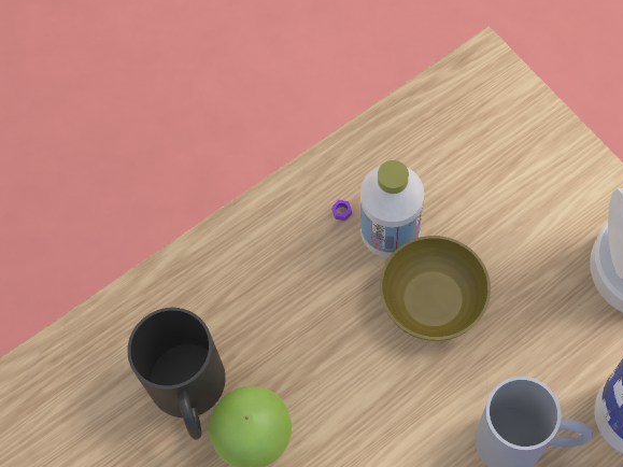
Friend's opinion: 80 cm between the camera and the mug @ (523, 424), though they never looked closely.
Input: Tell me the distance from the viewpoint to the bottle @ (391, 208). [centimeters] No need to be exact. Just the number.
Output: 109
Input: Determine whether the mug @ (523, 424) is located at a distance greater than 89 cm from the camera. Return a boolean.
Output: true
